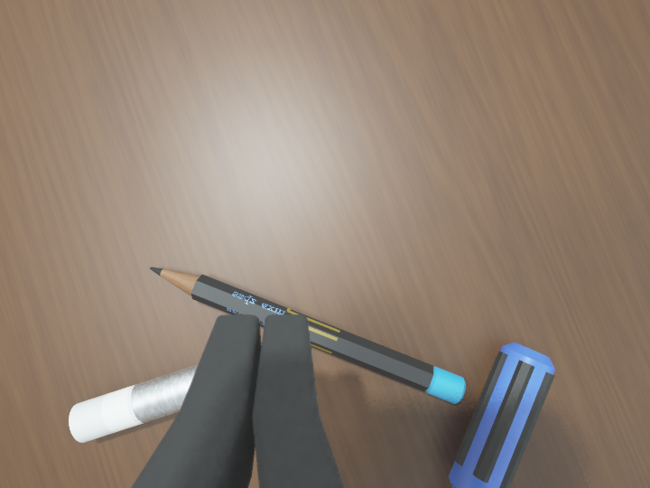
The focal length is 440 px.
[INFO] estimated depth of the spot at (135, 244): 17.5 cm
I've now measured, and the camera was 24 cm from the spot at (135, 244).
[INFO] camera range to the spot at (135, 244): 24 cm
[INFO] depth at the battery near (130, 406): 21.4 cm
